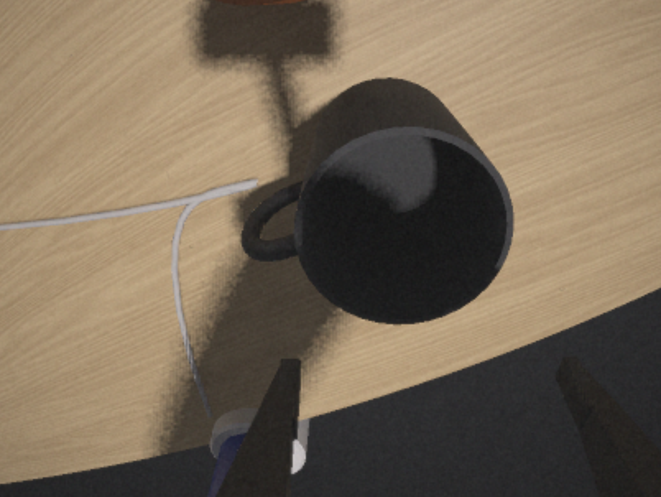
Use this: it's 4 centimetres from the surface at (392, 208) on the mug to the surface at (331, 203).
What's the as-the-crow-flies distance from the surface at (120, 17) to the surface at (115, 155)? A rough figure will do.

8 centimetres

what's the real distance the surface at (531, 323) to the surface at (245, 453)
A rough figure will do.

27 centimetres

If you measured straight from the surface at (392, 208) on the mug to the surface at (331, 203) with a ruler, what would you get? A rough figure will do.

4 centimetres

